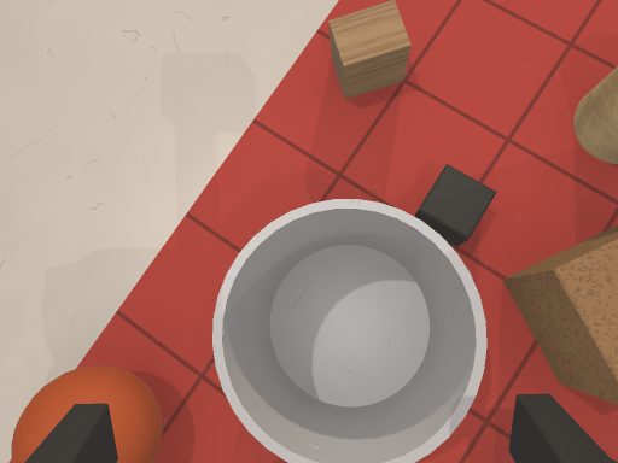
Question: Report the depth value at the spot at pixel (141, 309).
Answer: 23.3 cm

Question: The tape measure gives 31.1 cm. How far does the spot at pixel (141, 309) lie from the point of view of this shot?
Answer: 31.1 cm

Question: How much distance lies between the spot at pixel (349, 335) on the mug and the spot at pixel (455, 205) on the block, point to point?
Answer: 10.1 cm

